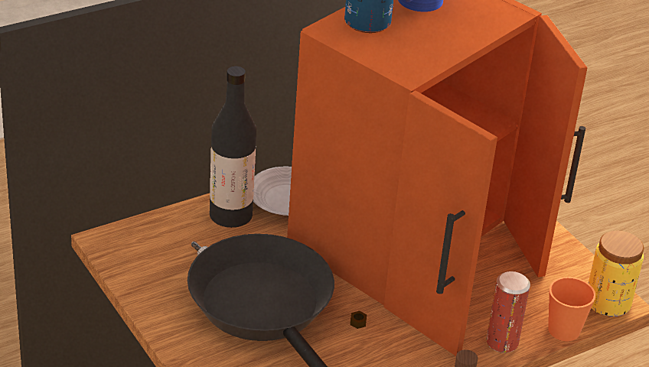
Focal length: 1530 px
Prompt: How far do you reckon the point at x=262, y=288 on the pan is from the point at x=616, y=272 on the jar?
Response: 0.6 m

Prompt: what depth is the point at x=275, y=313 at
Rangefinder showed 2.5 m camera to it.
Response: 2.5 m

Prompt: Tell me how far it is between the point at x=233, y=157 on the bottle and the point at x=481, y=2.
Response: 0.5 m

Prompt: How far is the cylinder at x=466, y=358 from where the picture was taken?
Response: 2.4 m

